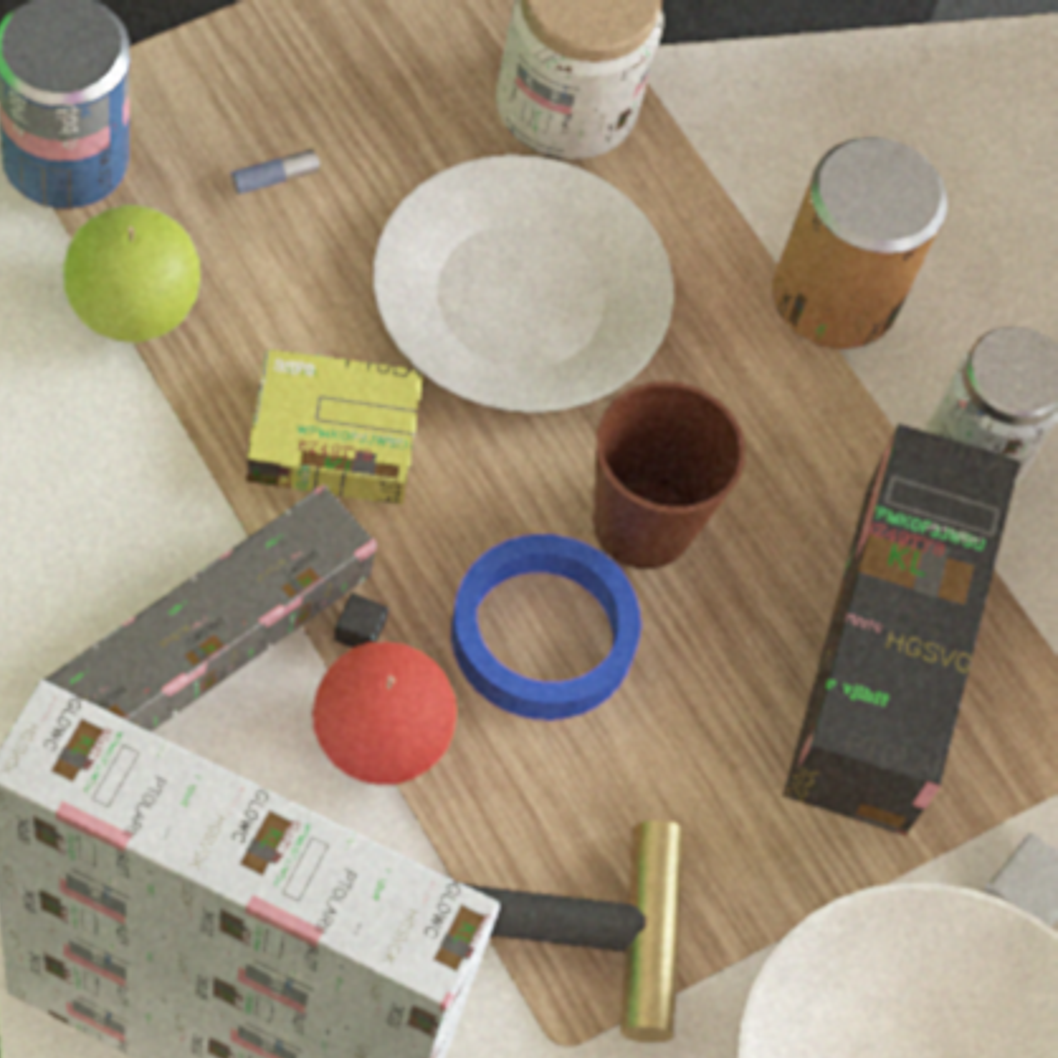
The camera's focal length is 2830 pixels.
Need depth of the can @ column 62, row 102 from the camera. about 1.53 m
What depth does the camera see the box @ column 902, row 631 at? about 1.46 m
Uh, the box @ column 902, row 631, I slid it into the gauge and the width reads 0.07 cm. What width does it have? Roughly 0.07 m. The 0.07 cm figure must have the wrong number or unit.
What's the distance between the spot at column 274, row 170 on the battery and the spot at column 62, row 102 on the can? about 0.15 m
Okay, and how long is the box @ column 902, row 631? about 0.21 m
